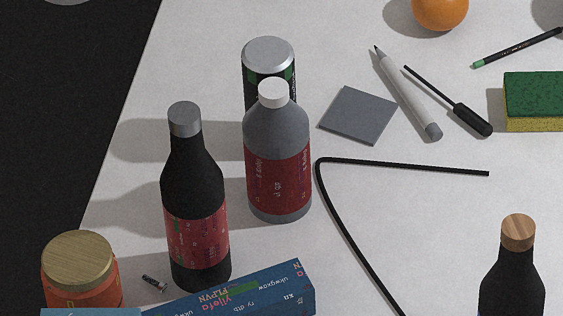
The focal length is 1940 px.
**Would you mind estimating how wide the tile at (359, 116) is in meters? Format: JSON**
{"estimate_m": 0.06}

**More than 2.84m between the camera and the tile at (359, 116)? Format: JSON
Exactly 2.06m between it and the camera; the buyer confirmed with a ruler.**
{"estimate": false}

